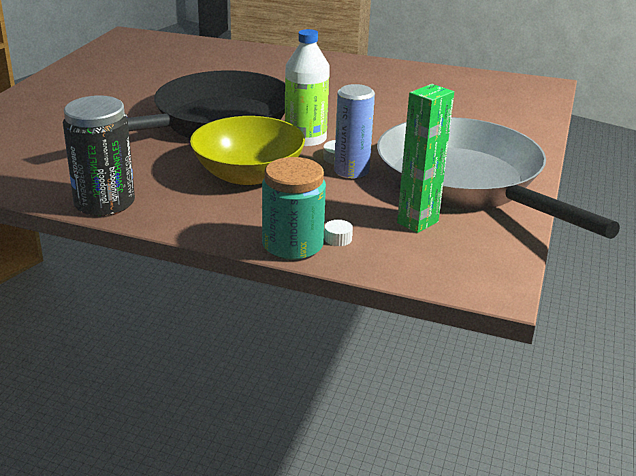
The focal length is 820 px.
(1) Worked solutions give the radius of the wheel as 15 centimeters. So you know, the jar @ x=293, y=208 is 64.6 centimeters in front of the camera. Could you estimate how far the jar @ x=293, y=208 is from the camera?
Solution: 64.6 centimeters
